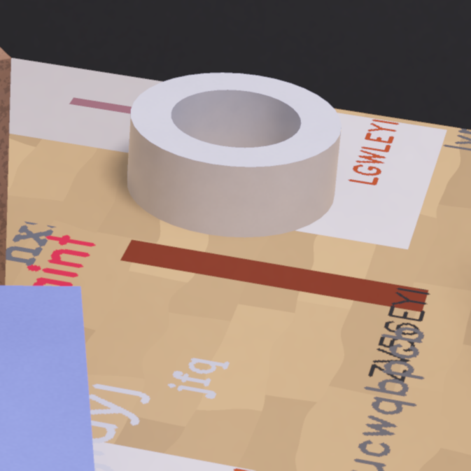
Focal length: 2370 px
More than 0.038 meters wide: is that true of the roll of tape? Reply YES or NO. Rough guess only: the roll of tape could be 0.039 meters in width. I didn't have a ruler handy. YES
